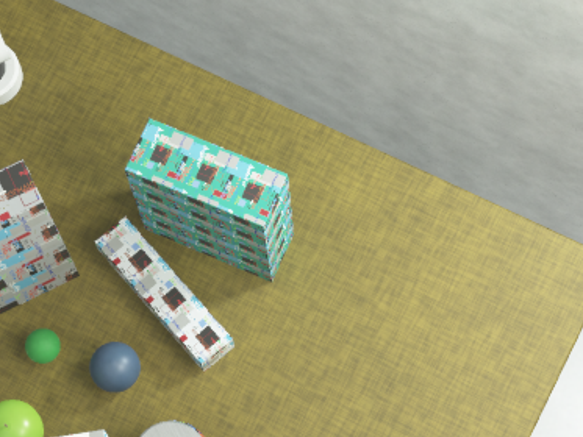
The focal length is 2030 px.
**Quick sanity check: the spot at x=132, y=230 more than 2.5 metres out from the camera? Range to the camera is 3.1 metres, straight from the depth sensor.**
Yep.

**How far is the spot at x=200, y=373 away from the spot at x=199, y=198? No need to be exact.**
0.4 metres.

